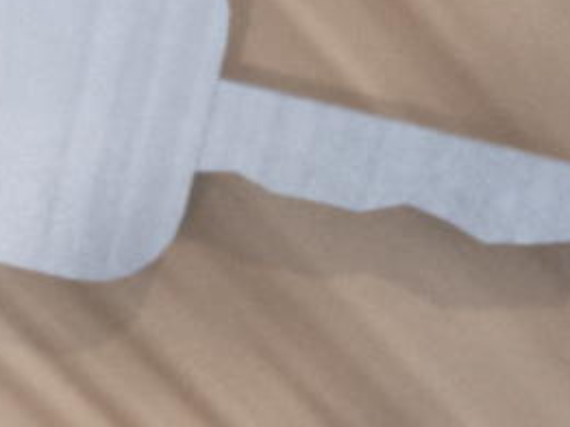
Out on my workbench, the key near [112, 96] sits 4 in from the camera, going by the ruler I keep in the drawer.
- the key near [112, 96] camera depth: 4 in
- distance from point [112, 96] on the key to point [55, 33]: 0.3 in
